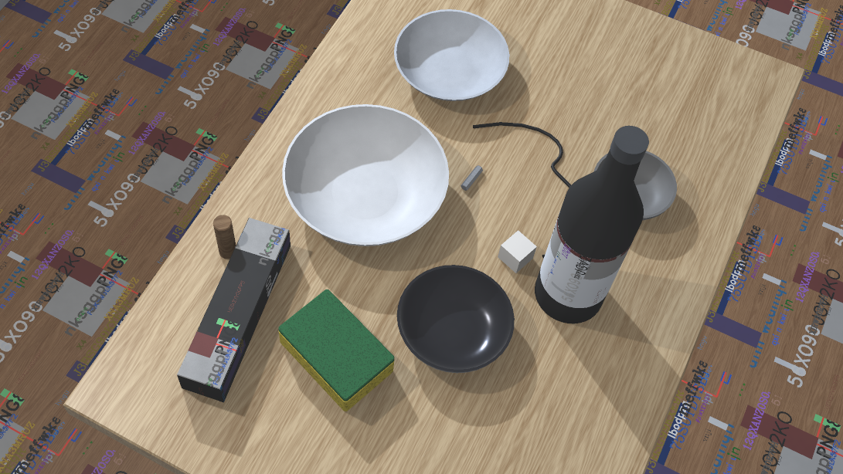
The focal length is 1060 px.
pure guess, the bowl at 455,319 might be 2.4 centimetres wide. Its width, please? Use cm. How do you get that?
Depth ≈ 113.9 cm
Edges: (397, 318), (514, 318)
Apparent span = 514 − 397 = 117 px
Actual span = depth × apparent span ÷ focal length = 113.9 × 117 ÷ 1060 = 12.6 cm
